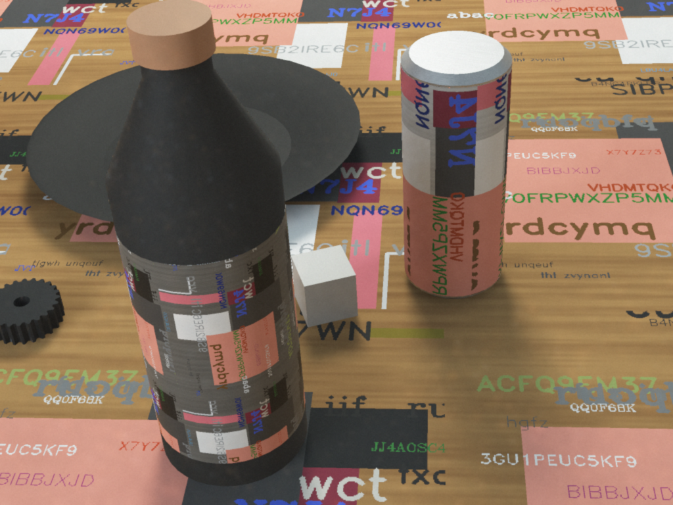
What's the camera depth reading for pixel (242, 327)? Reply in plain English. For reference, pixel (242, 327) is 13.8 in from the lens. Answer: Depth: 13.8 in.
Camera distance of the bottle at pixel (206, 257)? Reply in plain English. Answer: That's 13 in.
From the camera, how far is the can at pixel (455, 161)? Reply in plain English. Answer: That's 16.8 in.
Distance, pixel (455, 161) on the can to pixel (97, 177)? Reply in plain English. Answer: 8.7 in
